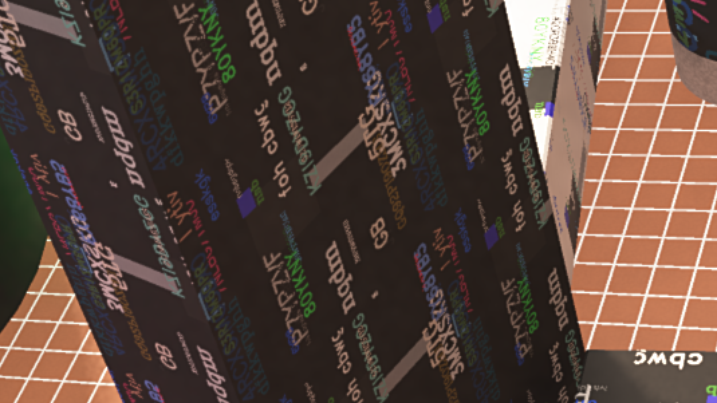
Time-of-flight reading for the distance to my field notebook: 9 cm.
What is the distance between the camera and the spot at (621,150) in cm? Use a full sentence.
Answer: In camera coordinates, the spot at (621,150) has a depth of 54.2 cm.
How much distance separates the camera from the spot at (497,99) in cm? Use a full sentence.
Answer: The spot at (497,99) has a depth from the camera of 42 cm.
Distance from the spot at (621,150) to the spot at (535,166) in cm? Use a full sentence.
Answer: From the spot at (535,166) to the spot at (621,150) it is 10.9 cm.
